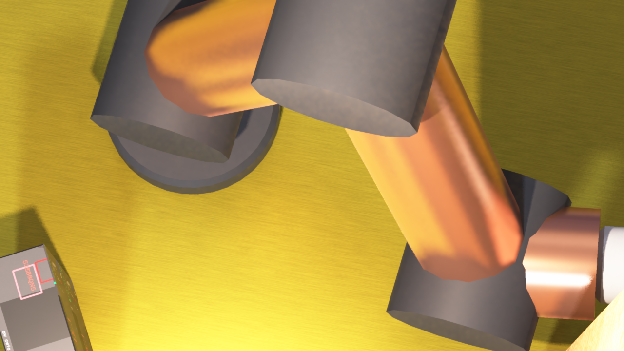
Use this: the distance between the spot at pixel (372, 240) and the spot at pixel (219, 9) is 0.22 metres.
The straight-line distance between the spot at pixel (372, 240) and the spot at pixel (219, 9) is 0.22 metres.
